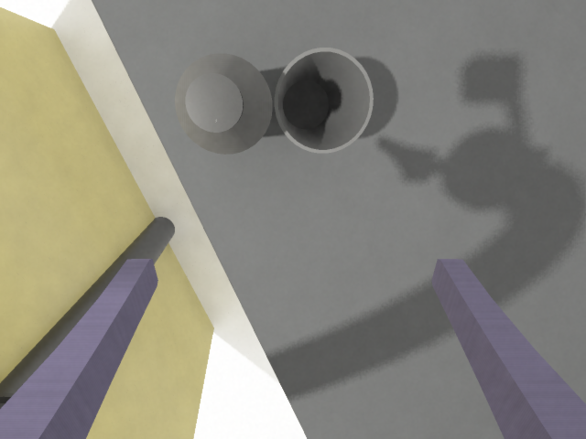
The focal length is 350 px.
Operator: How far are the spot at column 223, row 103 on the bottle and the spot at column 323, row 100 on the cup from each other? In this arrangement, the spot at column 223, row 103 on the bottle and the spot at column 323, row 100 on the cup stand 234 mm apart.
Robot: 234 mm
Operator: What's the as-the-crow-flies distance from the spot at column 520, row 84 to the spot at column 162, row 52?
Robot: 416 mm
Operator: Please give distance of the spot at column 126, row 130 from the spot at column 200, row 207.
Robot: 850 mm
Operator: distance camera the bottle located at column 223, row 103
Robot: 185 mm
